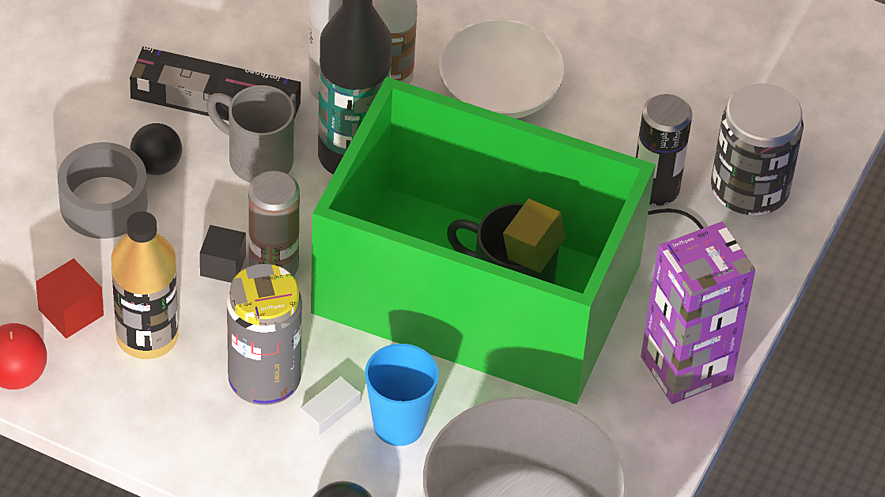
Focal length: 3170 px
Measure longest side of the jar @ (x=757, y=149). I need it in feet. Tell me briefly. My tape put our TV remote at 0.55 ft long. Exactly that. The true length of the jar @ (x=757, y=149), not its pixel size, is 0.5 ft.
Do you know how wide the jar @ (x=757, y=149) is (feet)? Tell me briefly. For the jar @ (x=757, y=149), the width is 0.3 ft.
